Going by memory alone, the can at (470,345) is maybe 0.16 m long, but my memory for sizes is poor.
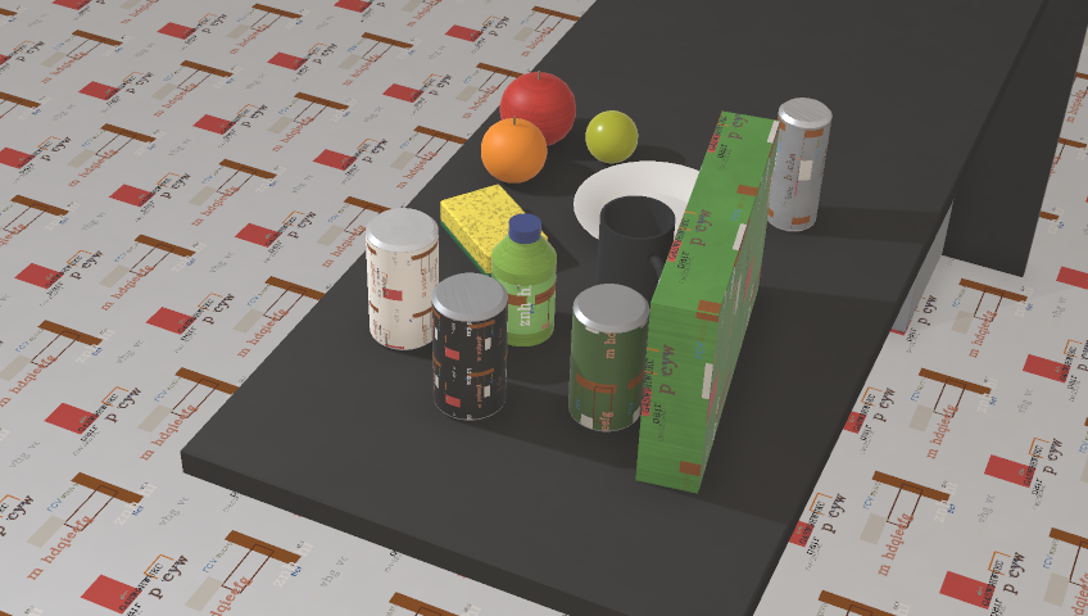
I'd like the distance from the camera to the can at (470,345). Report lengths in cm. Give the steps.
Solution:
Actual size ≈ 13.3 cm
Edge pixels: (469, 273), (469, 420)
Apparent size = 420 - 273 = 147 px
Focal length ≈ 1710 px
Distance from the camera = focal length × actual size / apparent size = 1710 × 13.3 / 147 = 154.7 cm
